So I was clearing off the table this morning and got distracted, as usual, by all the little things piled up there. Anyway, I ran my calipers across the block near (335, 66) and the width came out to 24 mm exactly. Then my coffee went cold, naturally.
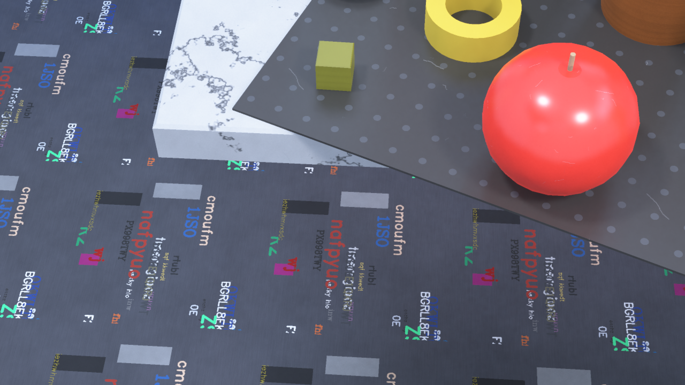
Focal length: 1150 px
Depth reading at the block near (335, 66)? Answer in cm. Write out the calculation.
Real size: about 2.4 cm (your figure)
Edges: (316, 64), (353, 67)
Apparent size = sqrt((353 - 316)^2 + (67 - 64)^2) = 37 px
Depth = focal length * real size / apparent size = 1150 * 2.4 / 37 = 74.6 cm
